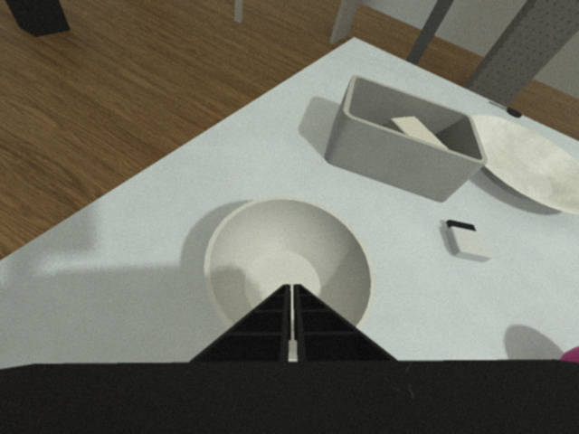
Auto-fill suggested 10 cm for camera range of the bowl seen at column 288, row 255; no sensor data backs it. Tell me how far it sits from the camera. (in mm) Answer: 200 millimeters.
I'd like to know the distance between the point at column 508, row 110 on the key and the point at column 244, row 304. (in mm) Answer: 575 millimeters.
